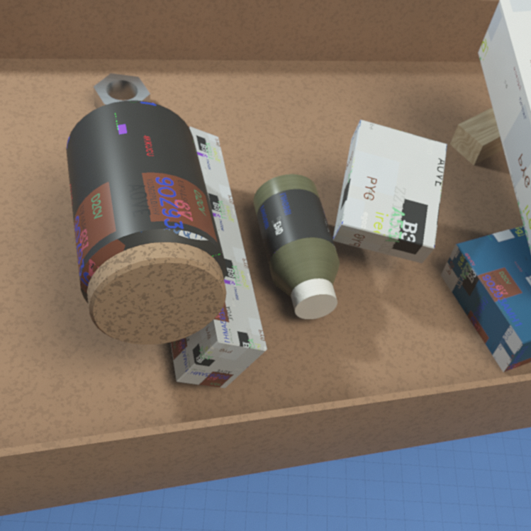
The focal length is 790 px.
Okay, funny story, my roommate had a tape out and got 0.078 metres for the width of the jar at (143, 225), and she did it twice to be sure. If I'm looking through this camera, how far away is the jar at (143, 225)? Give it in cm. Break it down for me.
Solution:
True size ≈ 7.8 cm (as stated)
Edges: (74, 229), (213, 214)
Size in the image = √((213 - 74)² + (229 - 214)²) = 140 px
Depth = focal length · true size / size in the image = 790 · 7.8 / 140 = 44.0 cm
